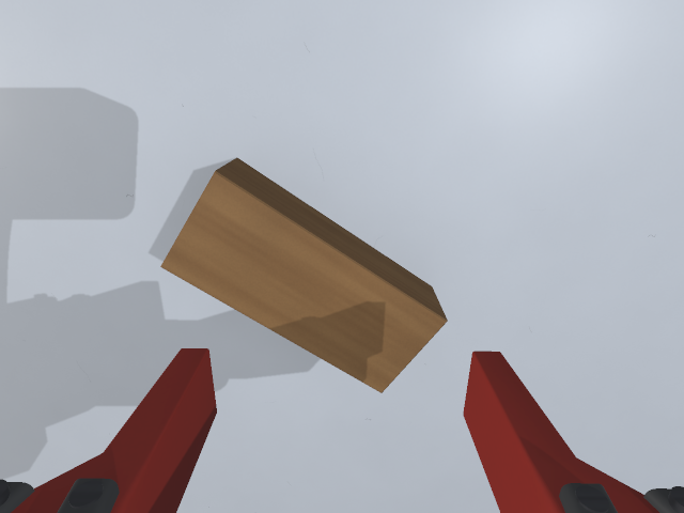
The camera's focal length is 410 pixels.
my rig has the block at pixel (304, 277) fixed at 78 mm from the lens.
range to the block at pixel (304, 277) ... 78 mm
